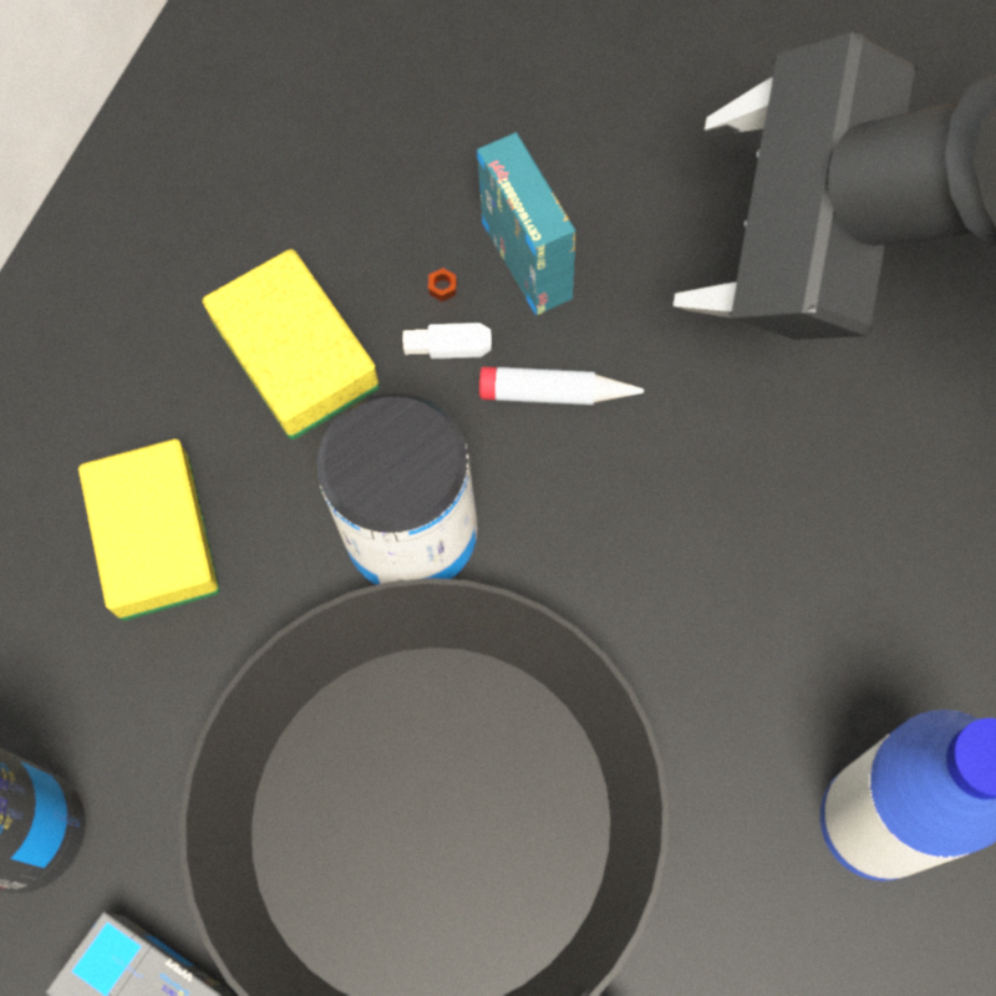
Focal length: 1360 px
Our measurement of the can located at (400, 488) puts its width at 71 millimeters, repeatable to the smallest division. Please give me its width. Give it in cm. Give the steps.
Real size: about 7.1 cm (given)
No estimate is needed, so the answer is 7.1 cm.
